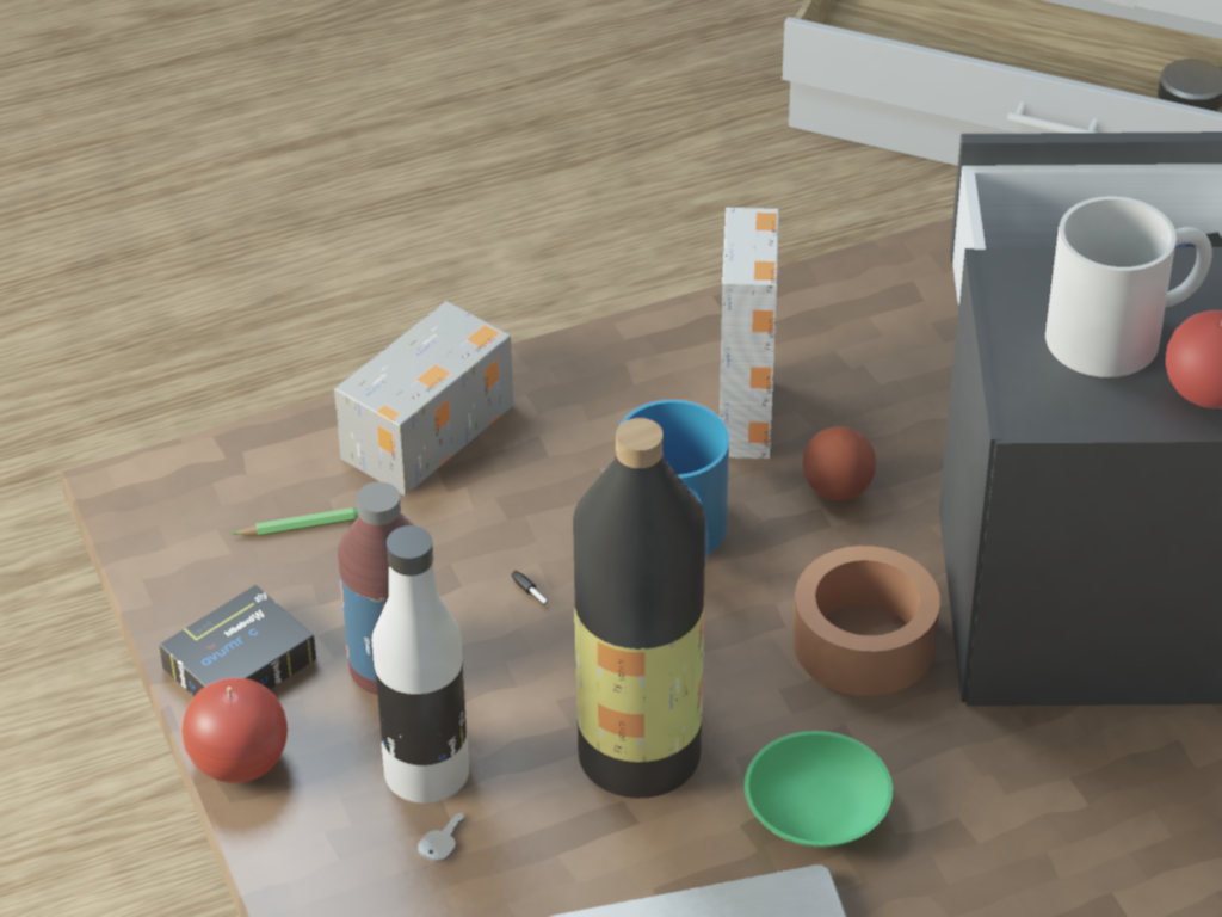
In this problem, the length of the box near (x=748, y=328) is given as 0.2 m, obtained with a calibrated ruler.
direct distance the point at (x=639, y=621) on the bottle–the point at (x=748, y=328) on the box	0.4 m.
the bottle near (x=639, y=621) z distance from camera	2 m.
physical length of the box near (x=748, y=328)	0.2 m.
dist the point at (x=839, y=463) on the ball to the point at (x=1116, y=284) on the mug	0.4 m.
